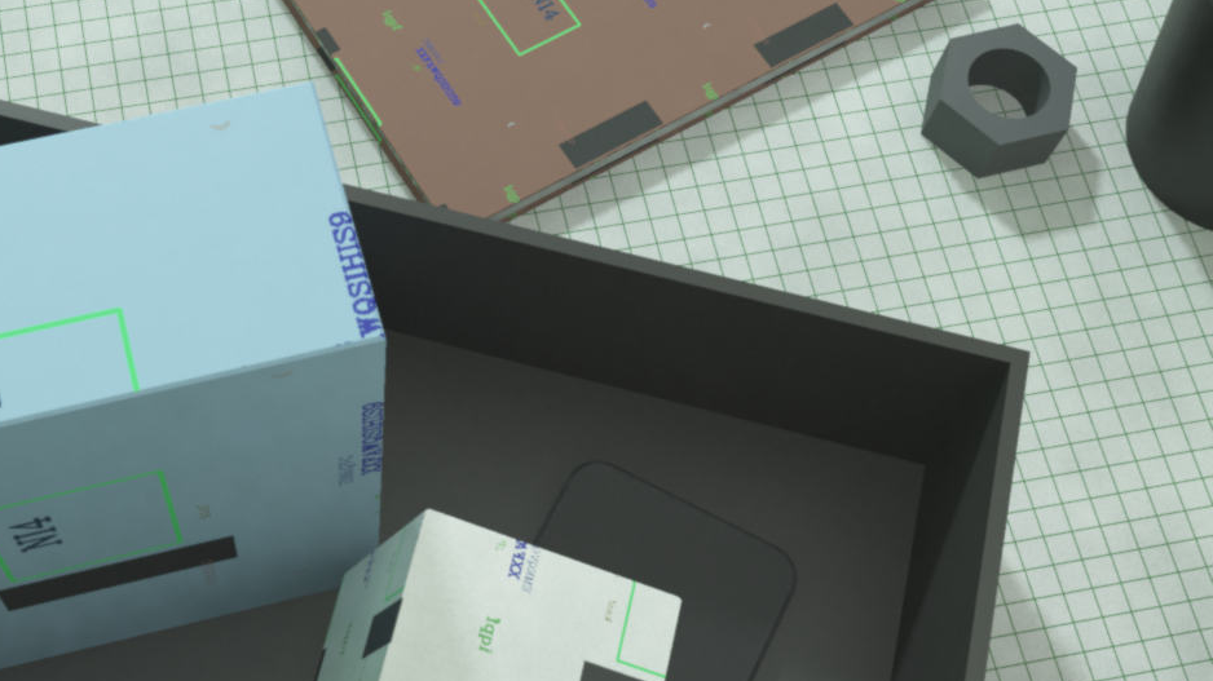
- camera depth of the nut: 55 centimetres
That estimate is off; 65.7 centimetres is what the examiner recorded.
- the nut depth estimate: 65.7 centimetres
